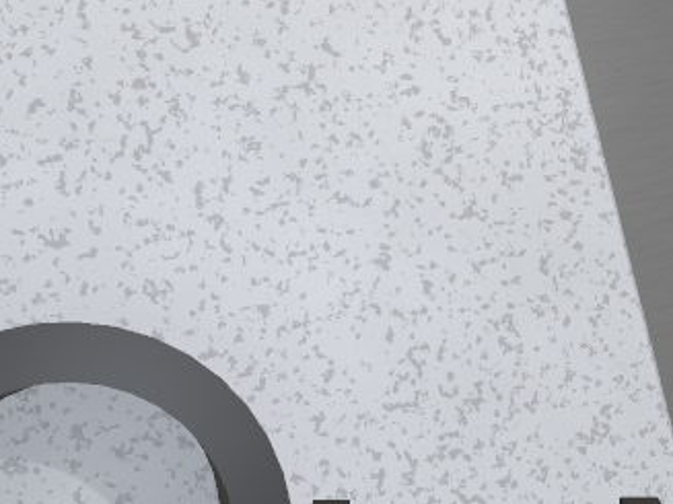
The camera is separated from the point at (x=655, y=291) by 108cm.
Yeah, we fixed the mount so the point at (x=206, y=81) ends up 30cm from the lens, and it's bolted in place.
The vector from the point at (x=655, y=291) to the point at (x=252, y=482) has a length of 92cm.
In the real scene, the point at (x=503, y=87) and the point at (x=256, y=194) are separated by 8cm, point to point.
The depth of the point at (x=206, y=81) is 30cm.
